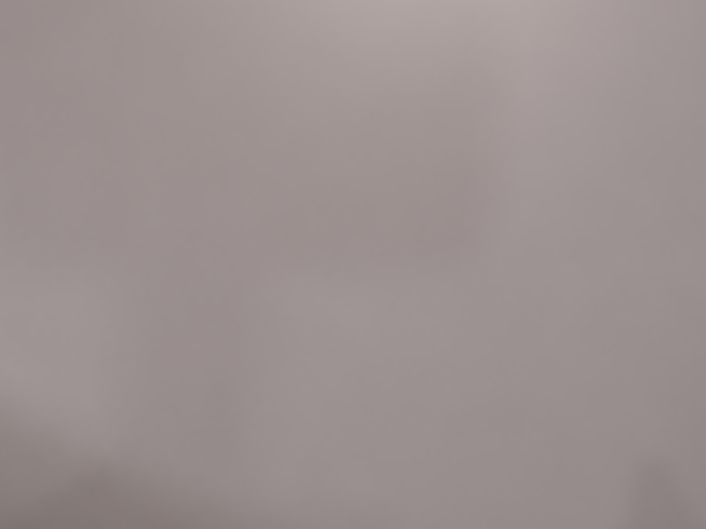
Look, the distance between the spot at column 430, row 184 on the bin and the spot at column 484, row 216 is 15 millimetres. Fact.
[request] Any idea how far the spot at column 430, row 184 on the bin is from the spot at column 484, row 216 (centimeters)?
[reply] 1.5 cm
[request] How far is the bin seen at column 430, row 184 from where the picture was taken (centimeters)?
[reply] 29.7 cm
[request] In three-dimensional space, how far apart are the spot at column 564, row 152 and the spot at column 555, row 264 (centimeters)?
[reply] 2.8 cm
